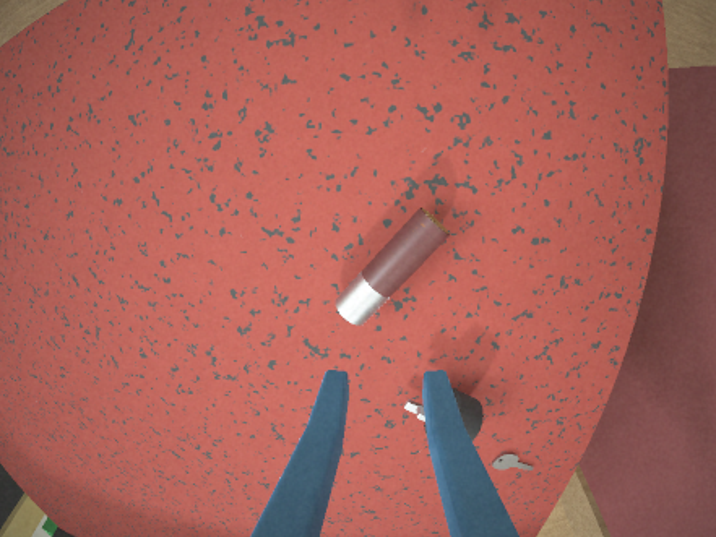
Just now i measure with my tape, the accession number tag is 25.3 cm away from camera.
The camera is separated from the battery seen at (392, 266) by 17.9 cm.
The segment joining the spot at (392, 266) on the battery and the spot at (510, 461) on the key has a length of 22 cm.
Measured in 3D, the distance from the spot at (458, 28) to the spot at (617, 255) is 16.8 cm.
